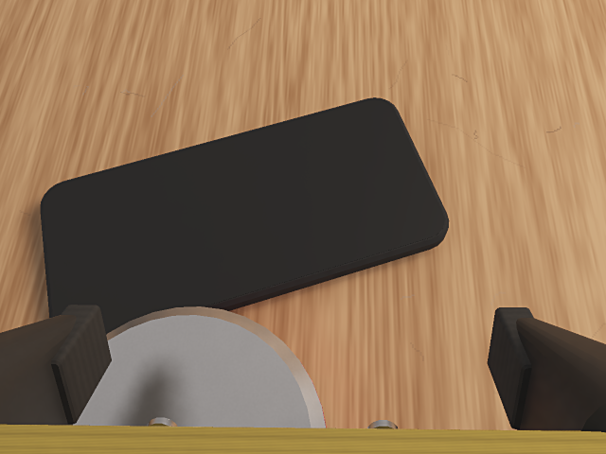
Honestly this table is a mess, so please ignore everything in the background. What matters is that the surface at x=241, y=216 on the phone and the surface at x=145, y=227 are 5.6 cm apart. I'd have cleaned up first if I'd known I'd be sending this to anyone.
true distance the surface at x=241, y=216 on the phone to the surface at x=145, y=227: 5.6 cm
